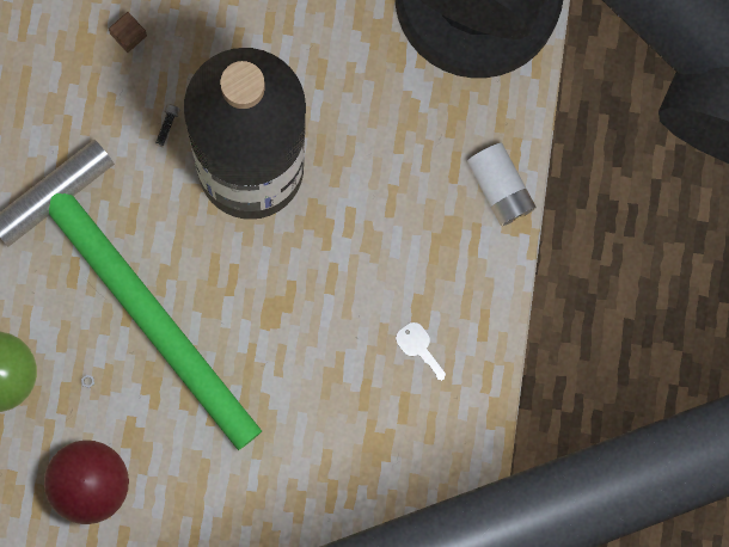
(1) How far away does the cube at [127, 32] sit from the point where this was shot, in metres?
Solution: In camera coordinates, the cube at [127, 32] has a depth of 1.77 m.
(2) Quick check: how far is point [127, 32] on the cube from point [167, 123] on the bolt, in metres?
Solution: As the crow flies, point [127, 32] on the cube to point [167, 123] on the bolt is 0.08 m.
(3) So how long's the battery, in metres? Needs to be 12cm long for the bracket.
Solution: The longest visible dimension of the battery is 0.06 m.
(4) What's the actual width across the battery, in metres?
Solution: Width-wise, the battery comes in at 0.03 m.
